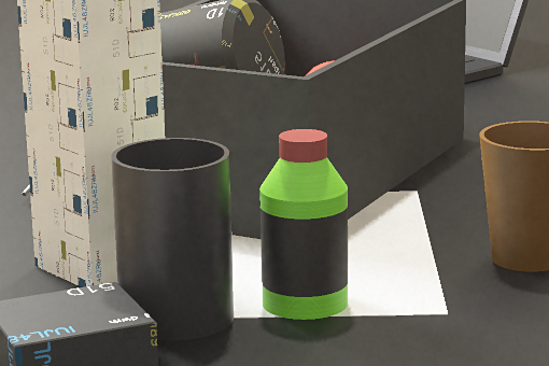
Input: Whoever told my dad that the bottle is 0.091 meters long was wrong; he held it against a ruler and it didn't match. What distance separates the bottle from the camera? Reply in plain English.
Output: 1.05 meters.
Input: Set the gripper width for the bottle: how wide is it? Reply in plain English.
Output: The bottle: about 0.053 meters.
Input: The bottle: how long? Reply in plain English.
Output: 0.118 meters end to end.
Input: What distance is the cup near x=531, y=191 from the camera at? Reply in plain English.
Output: The cup near x=531, y=191 sits about 1.119 meters away.
